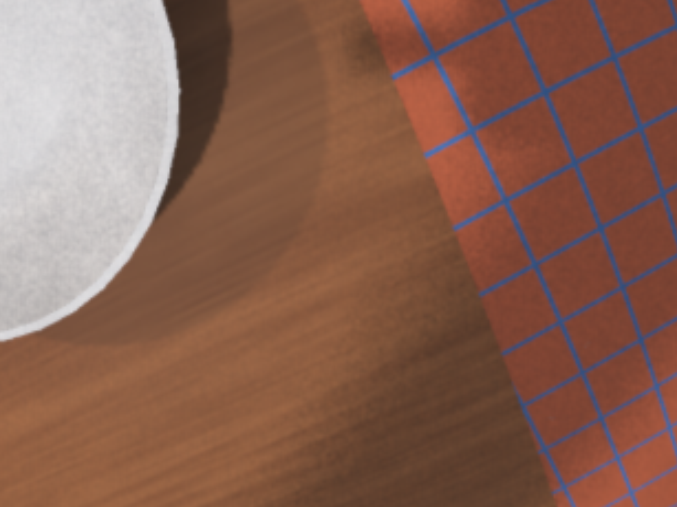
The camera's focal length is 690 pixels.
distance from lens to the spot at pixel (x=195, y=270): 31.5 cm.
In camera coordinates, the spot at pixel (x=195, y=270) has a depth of 31.5 cm.
